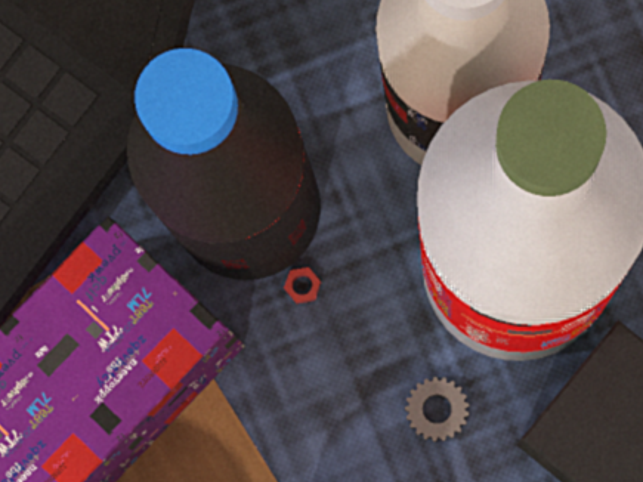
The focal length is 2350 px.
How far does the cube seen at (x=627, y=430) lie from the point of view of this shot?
~870 mm
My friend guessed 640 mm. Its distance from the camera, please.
~870 mm
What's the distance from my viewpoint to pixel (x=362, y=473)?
~930 mm
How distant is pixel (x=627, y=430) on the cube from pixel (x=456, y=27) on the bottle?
~199 mm
